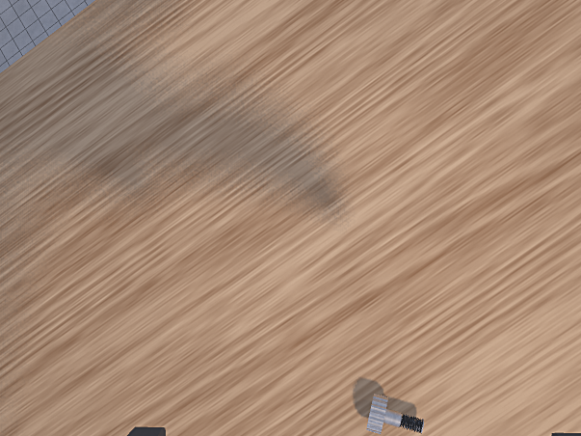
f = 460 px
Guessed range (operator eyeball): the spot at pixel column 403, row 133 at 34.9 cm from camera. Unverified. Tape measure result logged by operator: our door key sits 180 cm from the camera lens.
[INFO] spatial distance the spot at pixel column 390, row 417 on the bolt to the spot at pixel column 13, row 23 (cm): 133.8
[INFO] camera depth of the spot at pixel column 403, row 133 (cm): 27.2
